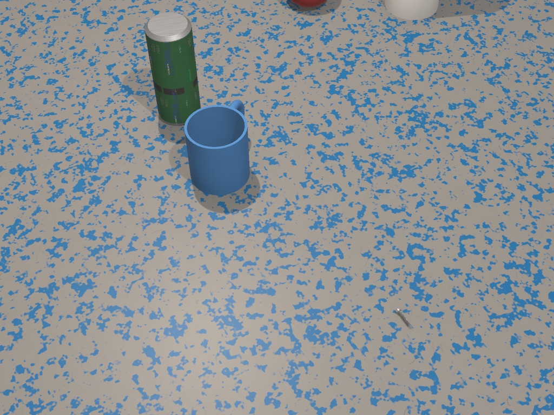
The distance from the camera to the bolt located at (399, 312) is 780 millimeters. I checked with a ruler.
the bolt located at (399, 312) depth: 780 millimeters
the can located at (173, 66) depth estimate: 889 millimeters
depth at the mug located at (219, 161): 846 millimeters
